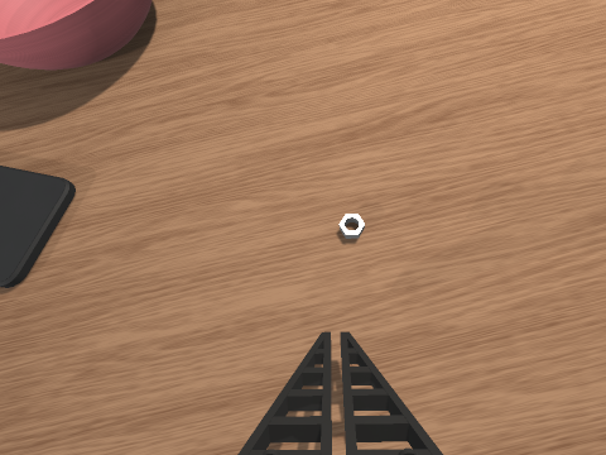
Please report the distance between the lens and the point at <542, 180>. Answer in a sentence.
That's 176 millimetres.
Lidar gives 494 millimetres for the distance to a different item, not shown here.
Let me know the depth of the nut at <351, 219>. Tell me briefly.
Approximately 181 millimetres.
